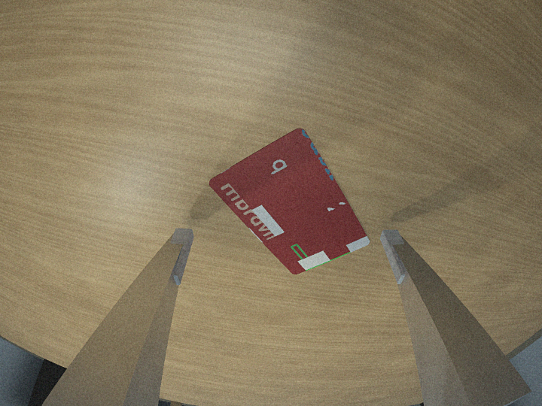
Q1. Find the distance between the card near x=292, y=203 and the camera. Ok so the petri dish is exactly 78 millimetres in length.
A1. 144 millimetres

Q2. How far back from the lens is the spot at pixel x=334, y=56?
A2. 100 millimetres

